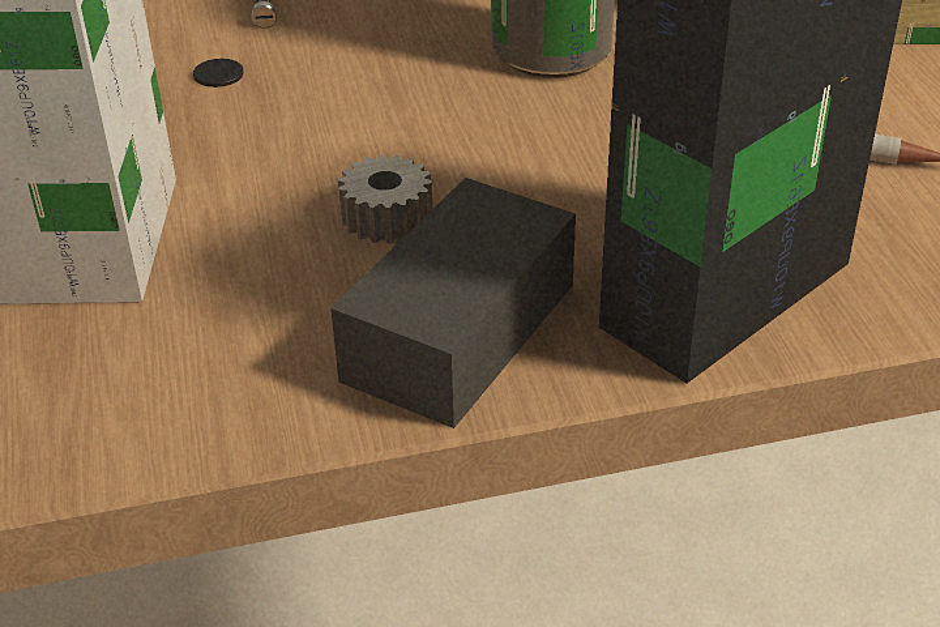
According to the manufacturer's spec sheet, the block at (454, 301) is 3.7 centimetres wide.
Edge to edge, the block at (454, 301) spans 3.7 centimetres.
